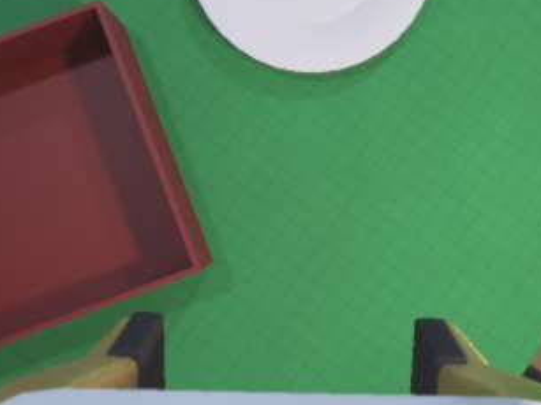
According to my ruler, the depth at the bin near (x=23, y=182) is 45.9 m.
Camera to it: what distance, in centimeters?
45.9 m can't be right. It looks like about 45.9 cm.

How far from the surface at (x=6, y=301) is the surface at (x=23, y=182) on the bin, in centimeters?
Just about 8.7 cm.

